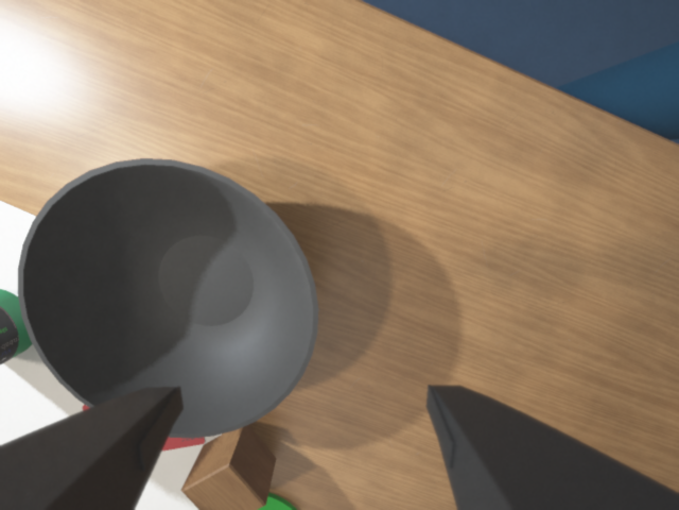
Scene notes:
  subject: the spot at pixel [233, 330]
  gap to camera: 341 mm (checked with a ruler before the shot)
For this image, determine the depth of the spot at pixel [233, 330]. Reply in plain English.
According to the information above, 341 mm.
